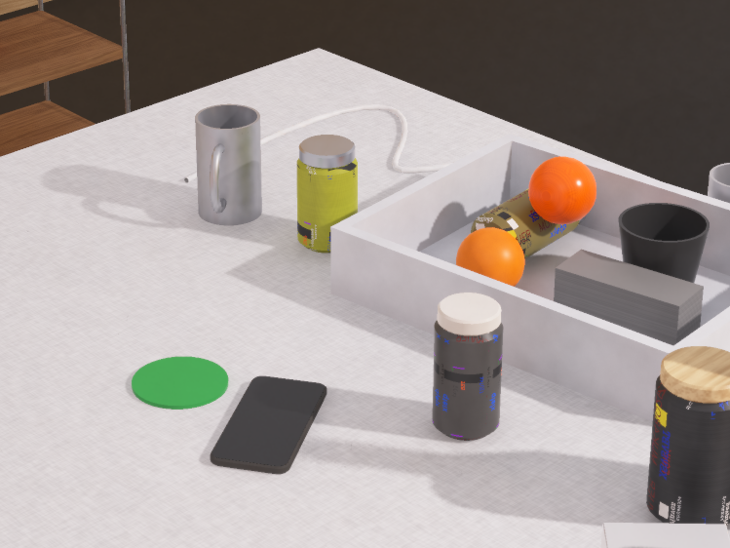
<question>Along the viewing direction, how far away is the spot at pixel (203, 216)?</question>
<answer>2.21m</answer>
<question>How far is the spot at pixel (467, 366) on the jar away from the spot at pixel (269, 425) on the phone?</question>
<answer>0.19m</answer>
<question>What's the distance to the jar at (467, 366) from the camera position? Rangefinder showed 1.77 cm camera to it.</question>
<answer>Roughly 1.77m. The 1.77 cm figure must have the wrong number or unit.</answer>
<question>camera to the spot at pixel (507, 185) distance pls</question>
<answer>2.23m</answer>
